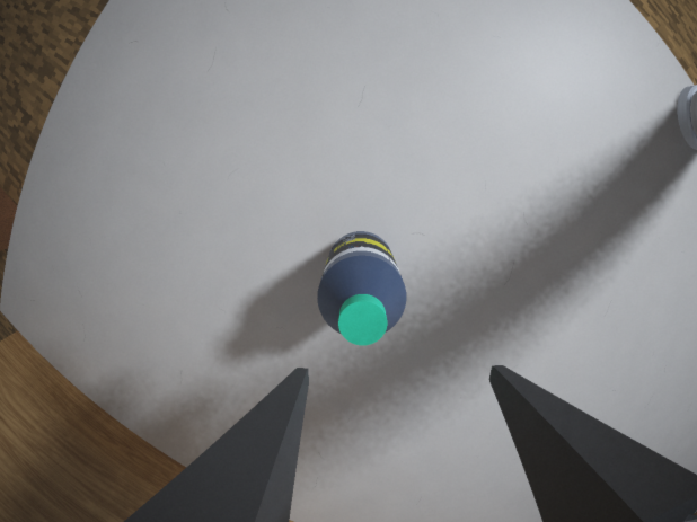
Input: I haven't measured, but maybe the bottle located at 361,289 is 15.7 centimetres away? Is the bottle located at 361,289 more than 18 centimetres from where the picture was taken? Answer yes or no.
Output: yes
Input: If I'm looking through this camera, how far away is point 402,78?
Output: 30.9 centimetres
